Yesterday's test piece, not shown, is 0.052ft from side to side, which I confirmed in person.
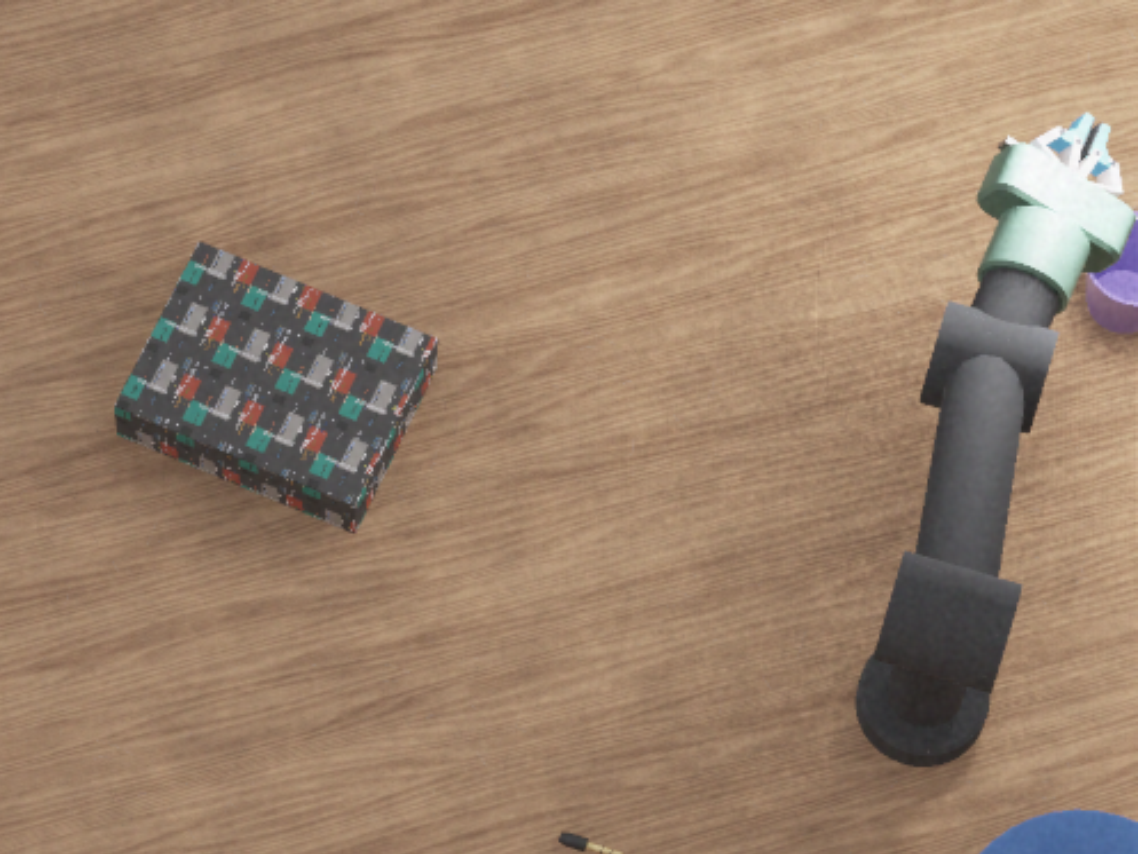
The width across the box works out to 0.7ft.
